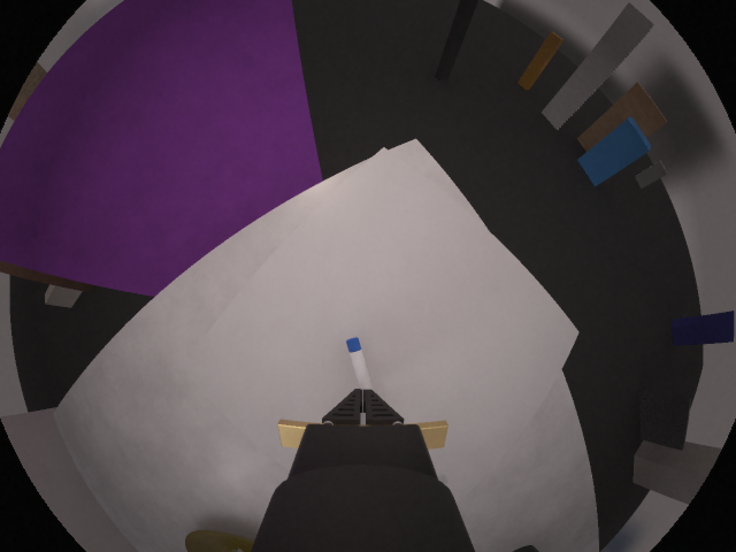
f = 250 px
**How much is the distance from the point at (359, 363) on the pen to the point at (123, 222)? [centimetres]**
About 62.5 cm.

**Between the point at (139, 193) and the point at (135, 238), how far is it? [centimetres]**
Approximately 15.7 cm.

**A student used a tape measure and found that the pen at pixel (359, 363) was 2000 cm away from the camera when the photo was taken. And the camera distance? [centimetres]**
It looks closer to 16.7 cm, so I'd double-check that 2000 cm.

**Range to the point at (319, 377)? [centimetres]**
Depth: 17.2 cm.

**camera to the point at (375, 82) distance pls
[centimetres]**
The point at (375, 82) sits about 114.9 cm away.

